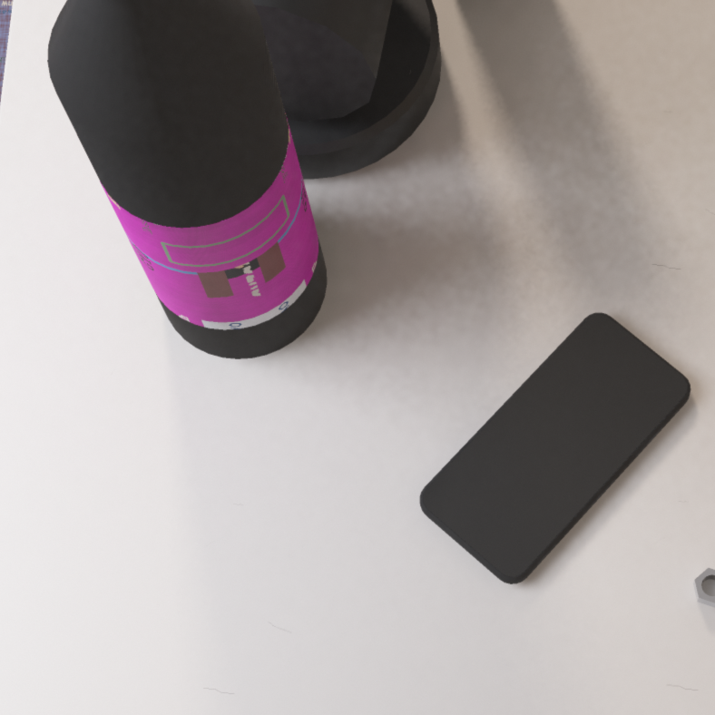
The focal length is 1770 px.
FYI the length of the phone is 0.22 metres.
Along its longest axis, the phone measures 0.22 metres.
